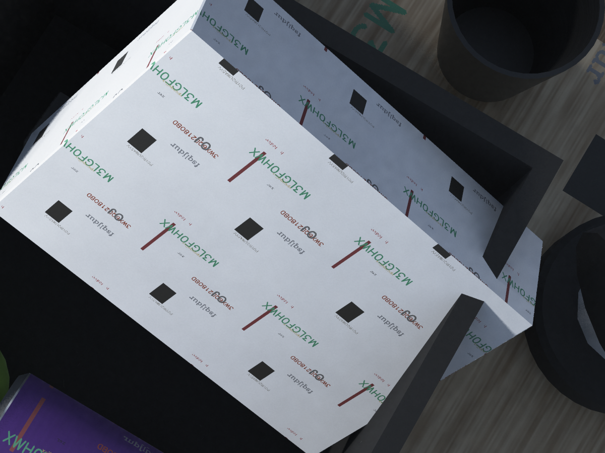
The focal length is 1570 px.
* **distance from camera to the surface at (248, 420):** 931 millimeters
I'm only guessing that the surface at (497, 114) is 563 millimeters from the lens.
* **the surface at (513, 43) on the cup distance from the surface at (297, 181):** 324 millimeters
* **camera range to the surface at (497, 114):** 986 millimeters
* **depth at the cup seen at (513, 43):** 992 millimeters
